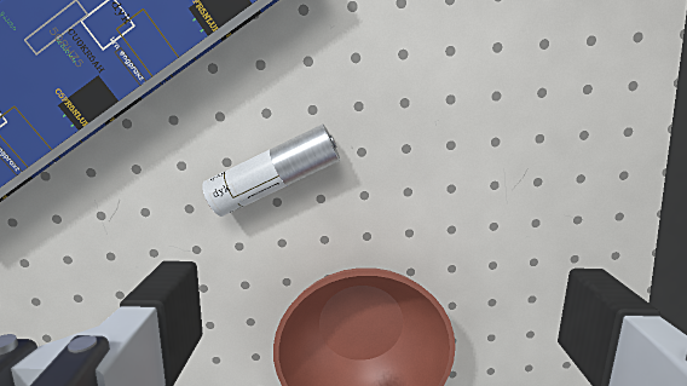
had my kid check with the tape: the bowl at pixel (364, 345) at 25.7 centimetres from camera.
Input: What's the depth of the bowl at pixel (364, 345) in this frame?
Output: 25.7 centimetres
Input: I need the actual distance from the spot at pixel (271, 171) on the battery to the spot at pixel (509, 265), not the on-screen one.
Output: 15.1 centimetres
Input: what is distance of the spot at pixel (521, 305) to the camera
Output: 25.7 centimetres
